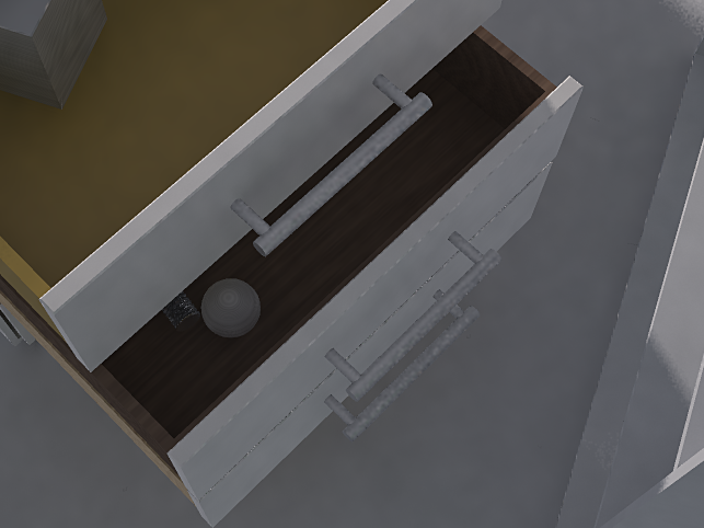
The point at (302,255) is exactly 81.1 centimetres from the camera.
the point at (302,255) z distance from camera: 81.1 centimetres
